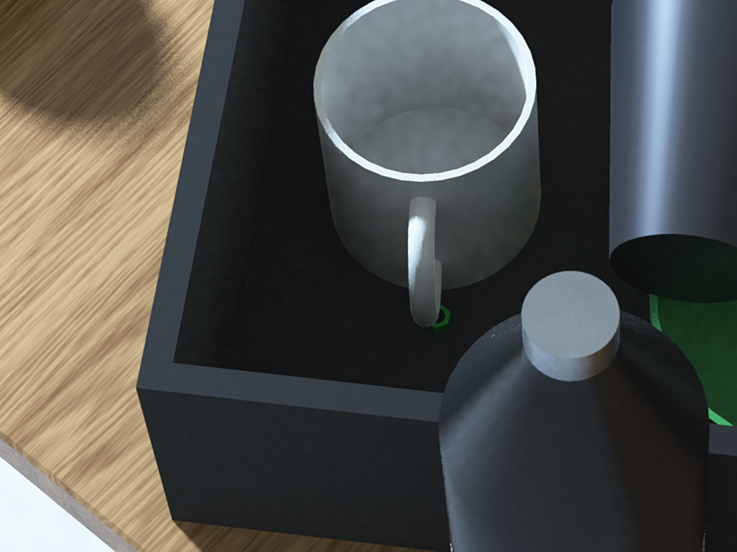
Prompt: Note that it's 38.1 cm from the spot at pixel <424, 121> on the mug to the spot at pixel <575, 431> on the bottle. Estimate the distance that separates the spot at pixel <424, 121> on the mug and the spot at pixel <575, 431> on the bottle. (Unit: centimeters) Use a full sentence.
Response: The 3D distance between the spot at pixel <424, 121> on the mug and the spot at pixel <575, 431> on the bottle comes to 38.1 cm.

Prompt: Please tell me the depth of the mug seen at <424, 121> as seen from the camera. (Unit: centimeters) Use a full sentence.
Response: Along the camera's viewing axis, the mug seen at <424, 121> is 150.3 cm out.

